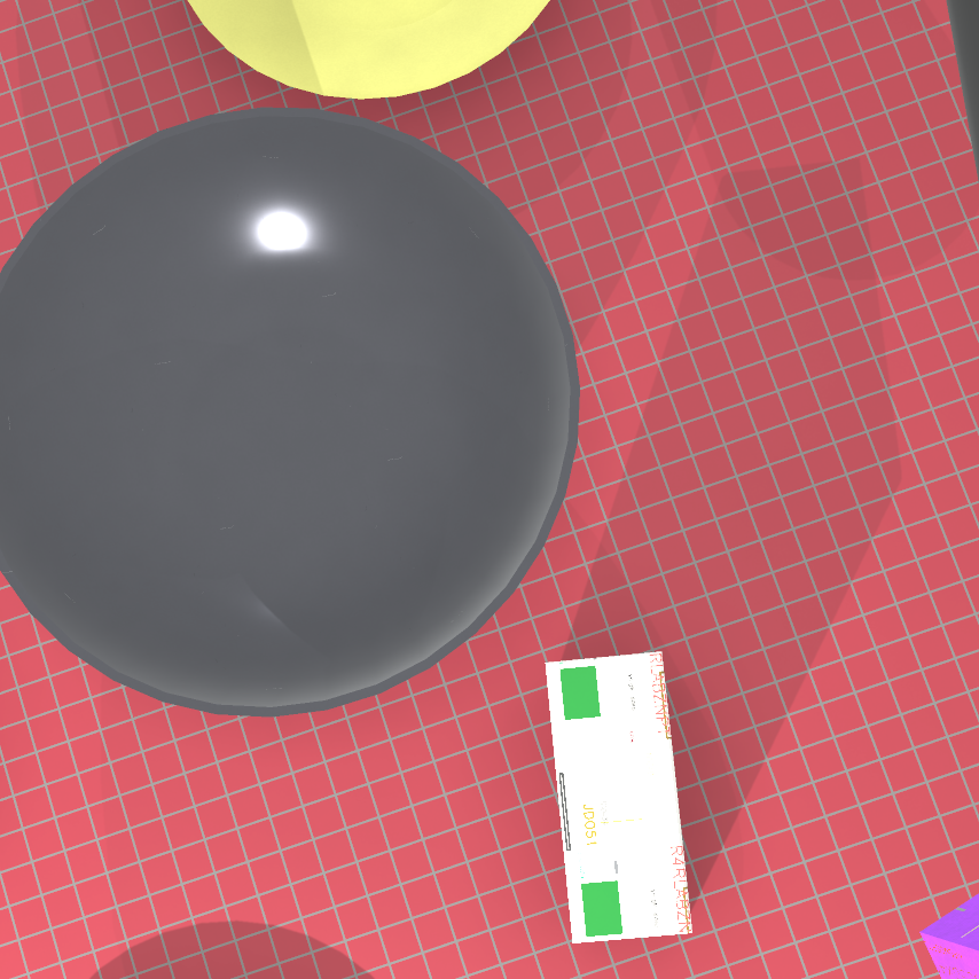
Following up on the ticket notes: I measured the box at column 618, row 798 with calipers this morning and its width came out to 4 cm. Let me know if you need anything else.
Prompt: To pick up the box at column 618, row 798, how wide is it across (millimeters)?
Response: 40

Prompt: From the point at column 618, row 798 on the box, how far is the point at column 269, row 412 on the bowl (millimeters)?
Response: 226

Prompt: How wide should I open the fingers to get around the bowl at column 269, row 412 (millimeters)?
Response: 231

